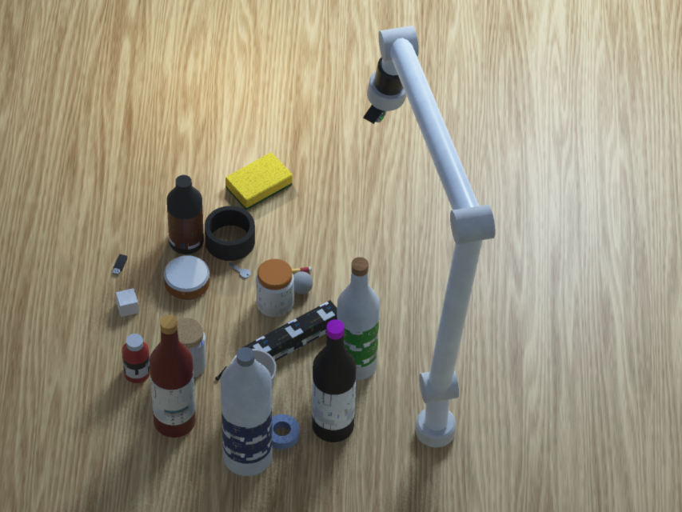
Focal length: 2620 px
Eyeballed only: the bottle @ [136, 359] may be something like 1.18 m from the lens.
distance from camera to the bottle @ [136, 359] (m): 4.73
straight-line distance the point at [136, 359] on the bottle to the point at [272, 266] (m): 0.31
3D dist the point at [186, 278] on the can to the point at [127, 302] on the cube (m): 0.12
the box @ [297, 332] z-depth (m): 4.8
